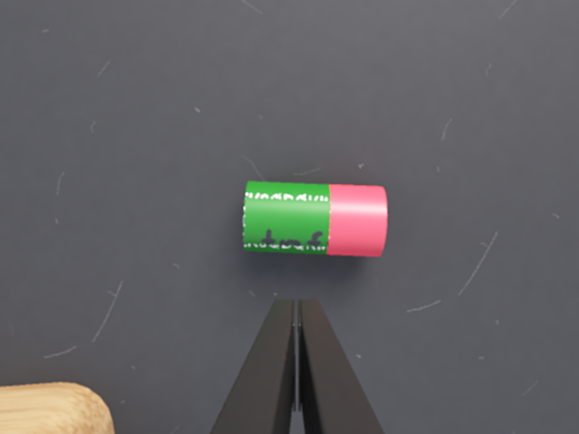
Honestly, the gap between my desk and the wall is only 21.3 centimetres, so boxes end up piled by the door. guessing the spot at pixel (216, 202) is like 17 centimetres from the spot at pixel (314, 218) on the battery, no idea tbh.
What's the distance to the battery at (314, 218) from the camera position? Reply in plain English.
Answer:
It's roughly 17.3 centimetres from the lens.
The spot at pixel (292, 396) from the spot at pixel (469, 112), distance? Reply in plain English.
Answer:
Around 12.9 centimetres, point to point.
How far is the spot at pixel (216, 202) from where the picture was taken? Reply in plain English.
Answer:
That's 19.8 centimetres.
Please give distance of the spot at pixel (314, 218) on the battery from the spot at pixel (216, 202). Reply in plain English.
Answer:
Straight line: 4.6 centimetres.
